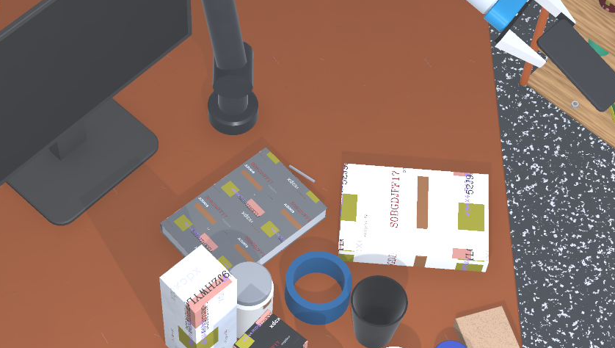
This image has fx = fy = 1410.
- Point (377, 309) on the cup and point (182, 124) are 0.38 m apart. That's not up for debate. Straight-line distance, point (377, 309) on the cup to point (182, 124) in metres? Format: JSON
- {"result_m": 0.38}
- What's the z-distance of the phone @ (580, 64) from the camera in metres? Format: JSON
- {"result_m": 1.79}
